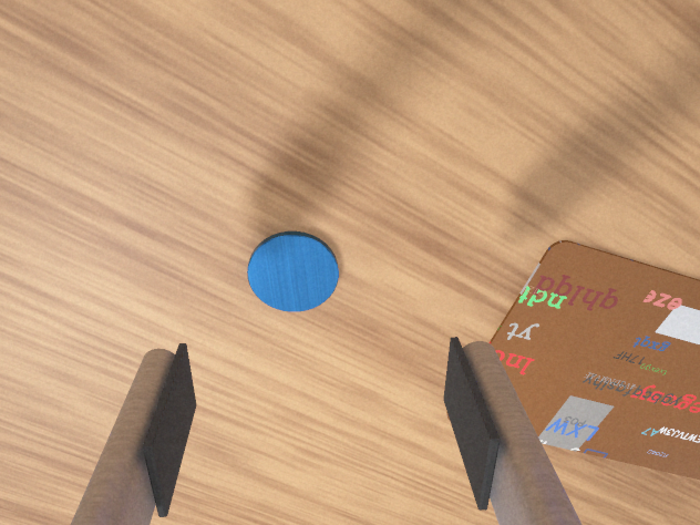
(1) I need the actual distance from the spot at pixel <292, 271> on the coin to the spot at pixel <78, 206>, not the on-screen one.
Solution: Approximately 44 millimetres.
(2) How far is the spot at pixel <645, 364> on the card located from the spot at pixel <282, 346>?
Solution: Looks like 84 millimetres.
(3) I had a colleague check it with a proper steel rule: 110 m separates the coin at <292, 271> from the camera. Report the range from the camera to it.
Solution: About 110 millimetres, going by the photo. Is 110 m a typo?
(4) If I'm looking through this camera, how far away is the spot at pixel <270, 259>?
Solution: Its depth is about 108 millimetres.
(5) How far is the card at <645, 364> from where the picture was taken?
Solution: Around 130 millimetres.
